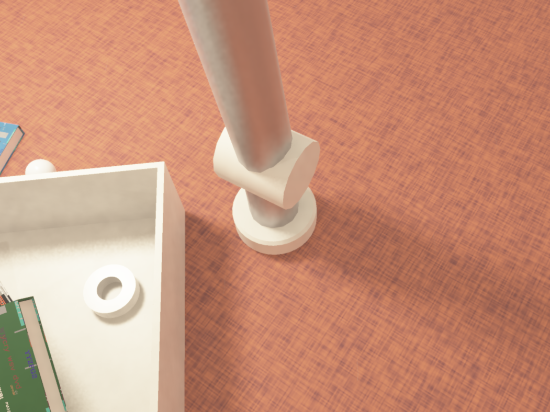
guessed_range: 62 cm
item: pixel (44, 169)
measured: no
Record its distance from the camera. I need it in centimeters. 79 cm from the camera.
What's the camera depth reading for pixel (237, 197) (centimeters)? About 75 cm from the camera.
